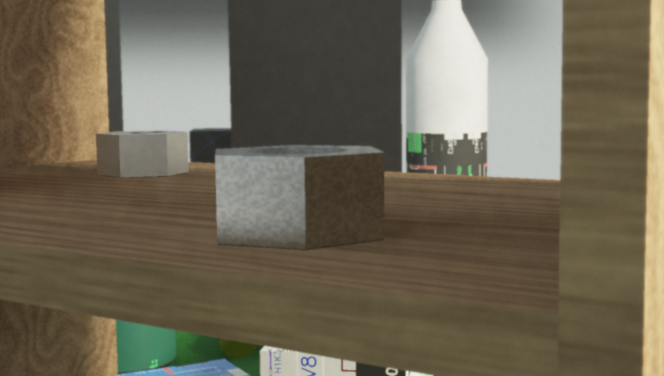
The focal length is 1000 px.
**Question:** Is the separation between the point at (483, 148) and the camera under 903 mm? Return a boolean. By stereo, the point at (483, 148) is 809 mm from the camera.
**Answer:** True

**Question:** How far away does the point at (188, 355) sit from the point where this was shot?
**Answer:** 587 mm

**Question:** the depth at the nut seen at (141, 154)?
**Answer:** 301 mm

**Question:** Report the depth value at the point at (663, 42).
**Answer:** 113 mm

